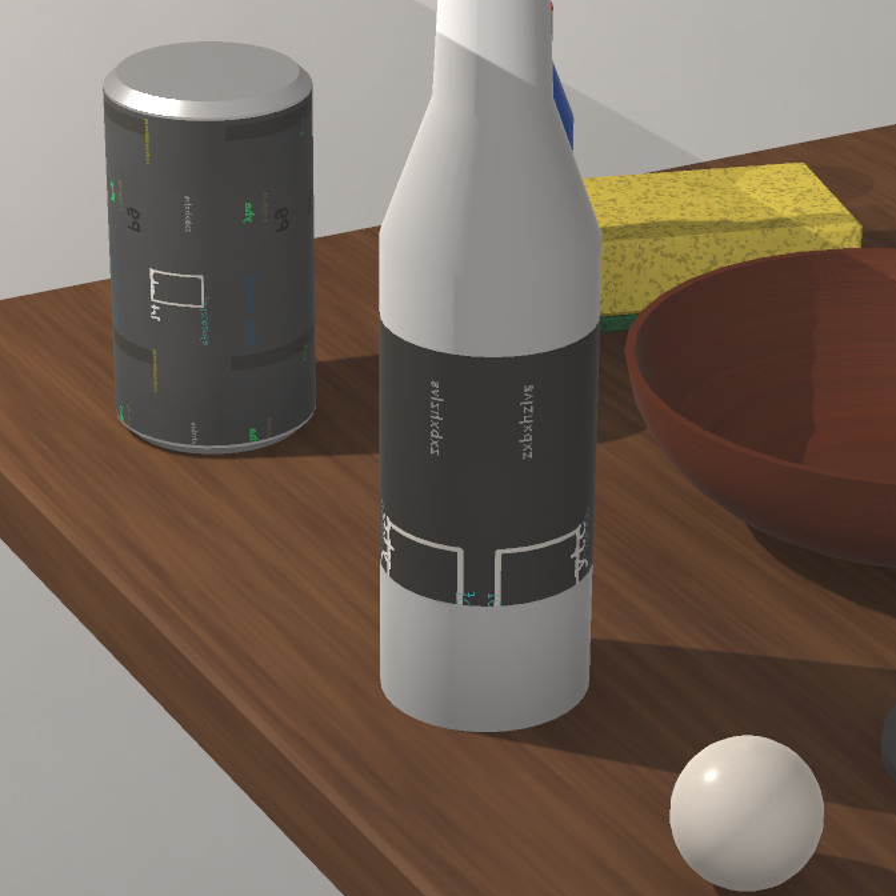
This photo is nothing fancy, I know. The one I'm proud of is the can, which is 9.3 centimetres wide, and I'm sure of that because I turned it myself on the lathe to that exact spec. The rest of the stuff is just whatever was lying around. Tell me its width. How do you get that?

Actual span ≈ 9.3 cm (from the question)
So the width is 9.3 cm.
